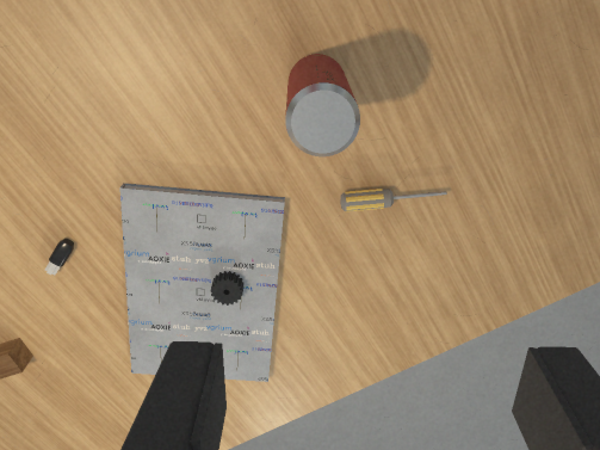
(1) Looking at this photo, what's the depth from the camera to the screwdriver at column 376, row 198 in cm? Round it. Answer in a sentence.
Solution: The range from the camera to the screwdriver at column 376, row 198 is 52 cm.
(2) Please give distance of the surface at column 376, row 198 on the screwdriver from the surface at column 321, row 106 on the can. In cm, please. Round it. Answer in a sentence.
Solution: The Euclidean distance from the surface at column 376, row 198 on the screwdriver to the surface at column 321, row 106 on the can measures 18 cm.
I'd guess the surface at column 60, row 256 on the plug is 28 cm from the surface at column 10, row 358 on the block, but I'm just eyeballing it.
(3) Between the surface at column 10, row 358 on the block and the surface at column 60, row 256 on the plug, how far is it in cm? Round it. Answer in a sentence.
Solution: A straight line from the surface at column 60, row 256 on the plug to the surface at column 10, row 358 on the block would be 14 cm long.
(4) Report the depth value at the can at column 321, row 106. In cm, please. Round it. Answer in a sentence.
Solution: Seen from the camera, the can at column 321, row 106 lies at a depth of 37 cm.
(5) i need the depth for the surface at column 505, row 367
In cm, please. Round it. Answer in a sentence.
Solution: The surface at column 505, row 367 sits 184 cm from the camera.
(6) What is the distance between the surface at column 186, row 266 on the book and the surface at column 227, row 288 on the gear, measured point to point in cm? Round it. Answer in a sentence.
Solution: The 3D distance between the surface at column 186, row 266 on the book and the surface at column 227, row 288 on the gear comes to 5 cm.
